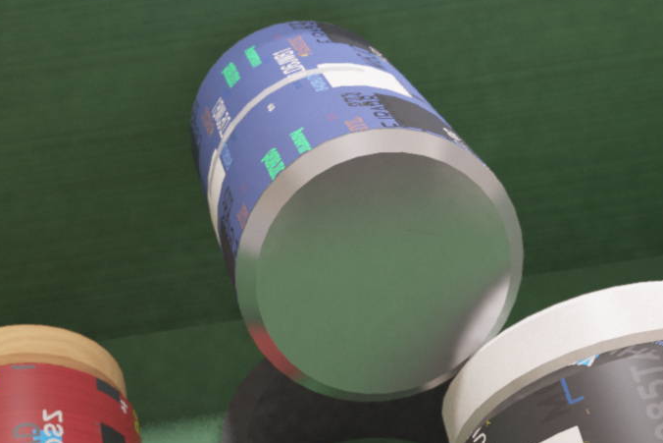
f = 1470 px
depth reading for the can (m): 0.32
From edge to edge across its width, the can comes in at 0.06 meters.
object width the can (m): 0.06
